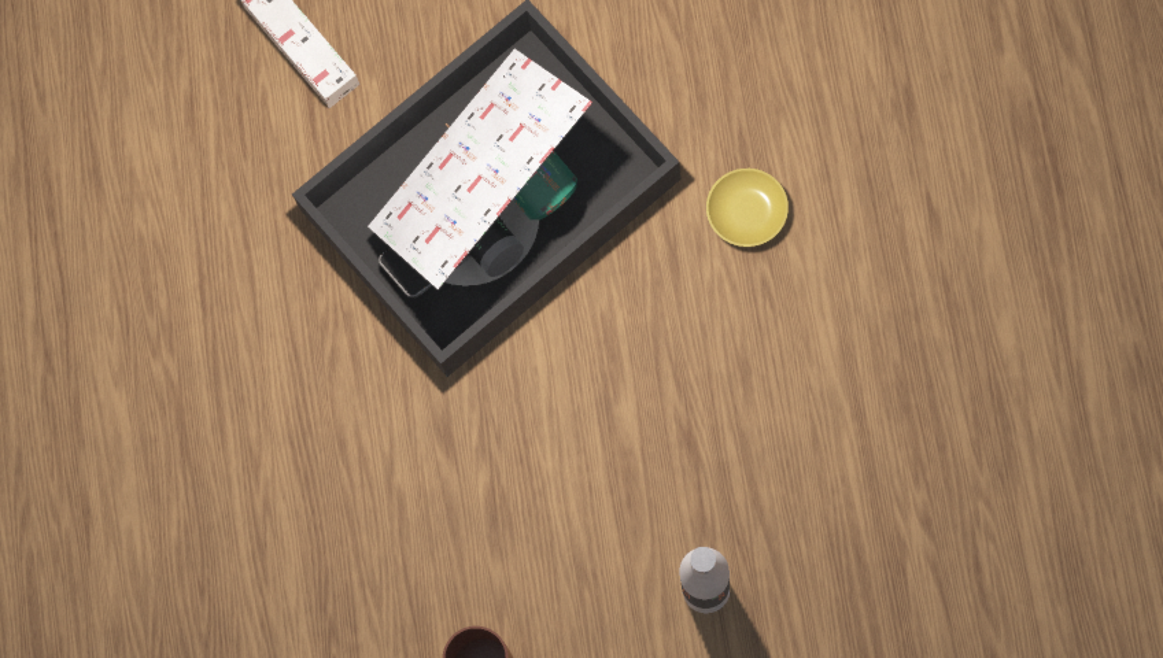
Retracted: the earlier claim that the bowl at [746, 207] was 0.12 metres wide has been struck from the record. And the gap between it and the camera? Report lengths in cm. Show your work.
Real size ≈ 10.5 cm
Edges: (706, 207), (787, 207)
Size in pixels = 787 − 706 = 81 px
Focal length ≈ 2650 px
Depth = focal length × real size ÷ size in pixels = 2650 × 10.5 ÷ 81 = 343.5 cm
